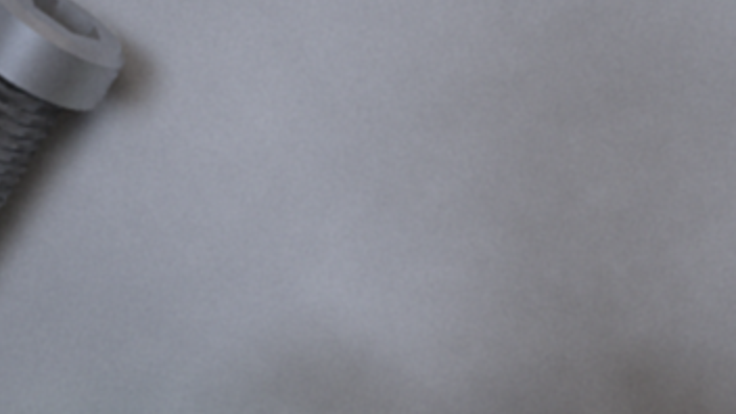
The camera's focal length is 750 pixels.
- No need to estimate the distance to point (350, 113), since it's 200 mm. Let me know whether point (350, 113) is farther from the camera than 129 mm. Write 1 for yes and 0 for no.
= 1
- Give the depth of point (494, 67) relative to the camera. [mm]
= 196
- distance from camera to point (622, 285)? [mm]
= 219
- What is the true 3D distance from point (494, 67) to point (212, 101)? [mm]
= 74
